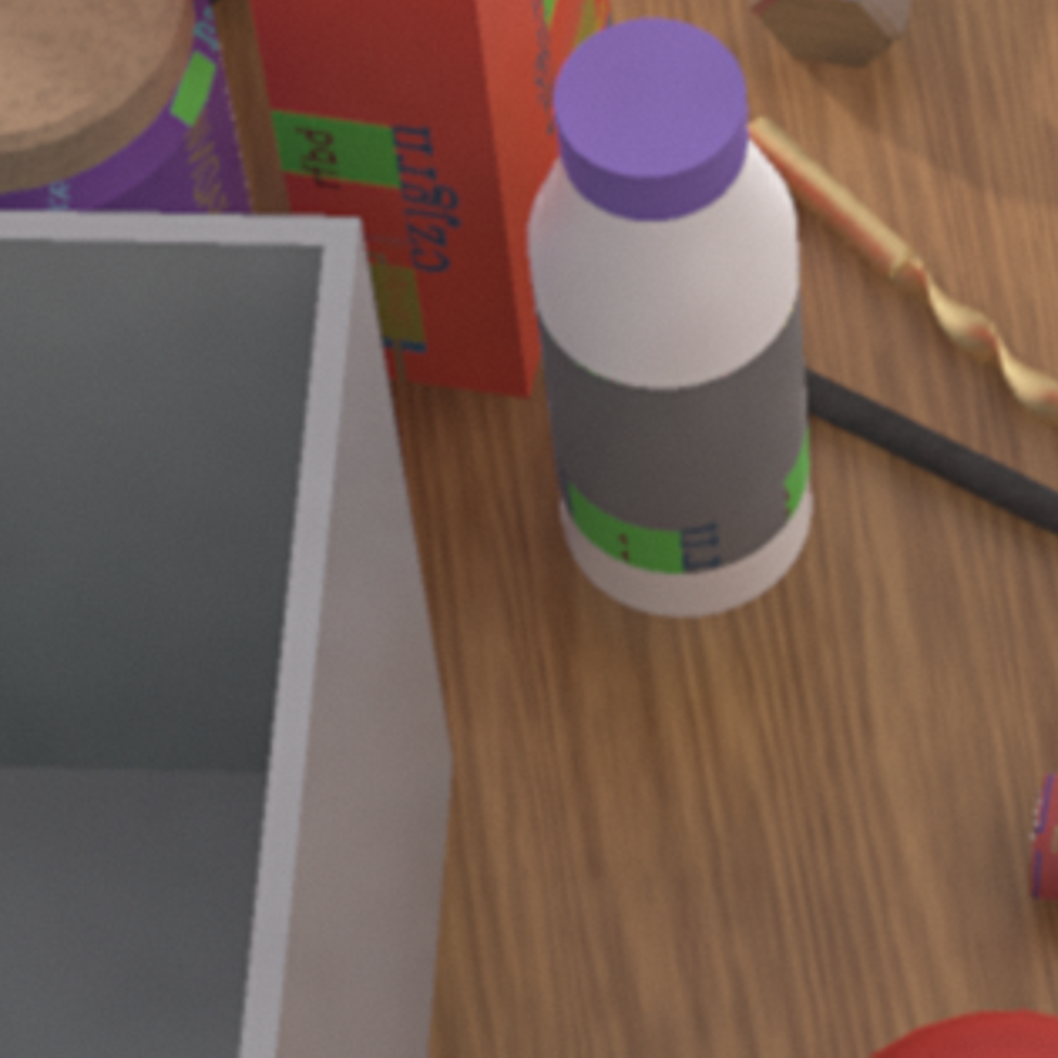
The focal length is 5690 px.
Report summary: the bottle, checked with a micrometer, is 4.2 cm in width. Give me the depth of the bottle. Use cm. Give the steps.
Physical span ≈ 4.2 cm, as given
Edges: (538, 328), (796, 308)
Span in pixels = √((796 - 538)² + (328 - 308)²) = 259 px
Distance from the camera = focal length × physical span / span in pixels = 5690 × 4.2 / 259 = 92.3 cm
